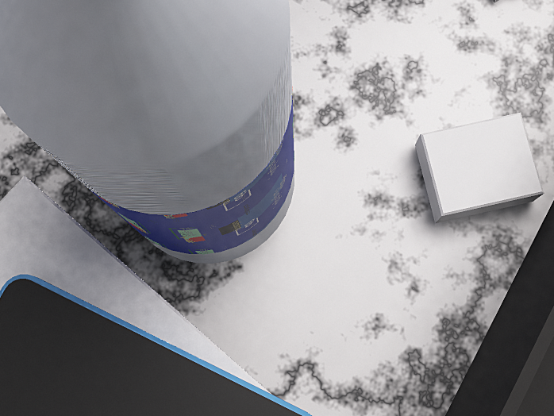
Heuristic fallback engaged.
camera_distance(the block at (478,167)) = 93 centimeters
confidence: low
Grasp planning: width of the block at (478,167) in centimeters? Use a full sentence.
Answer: The width across the block at (478,167) works out to 5.5cm.
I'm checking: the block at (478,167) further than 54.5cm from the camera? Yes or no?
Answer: no
